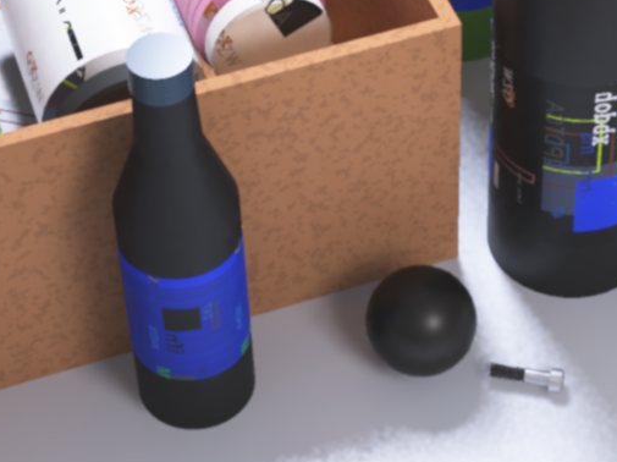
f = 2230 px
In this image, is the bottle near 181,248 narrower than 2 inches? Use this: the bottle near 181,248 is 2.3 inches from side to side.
no
